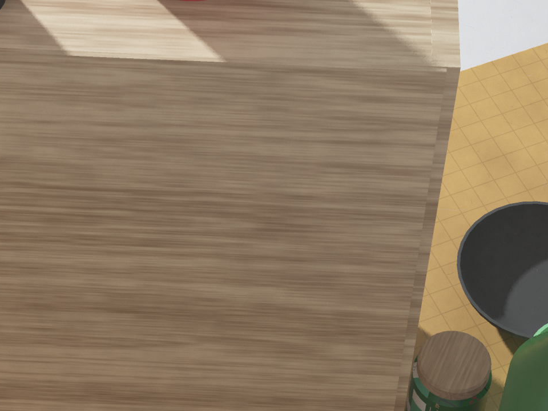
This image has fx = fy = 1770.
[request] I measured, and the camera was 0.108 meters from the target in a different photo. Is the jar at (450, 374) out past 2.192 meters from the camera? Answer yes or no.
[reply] No.
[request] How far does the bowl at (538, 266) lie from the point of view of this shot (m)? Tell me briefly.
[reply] The distance from the camera to the bowl at (538, 266) is 1.653 meters.
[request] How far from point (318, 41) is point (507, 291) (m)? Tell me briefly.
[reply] The distance from point (507, 291) to point (318, 41) is 0.6 meters.
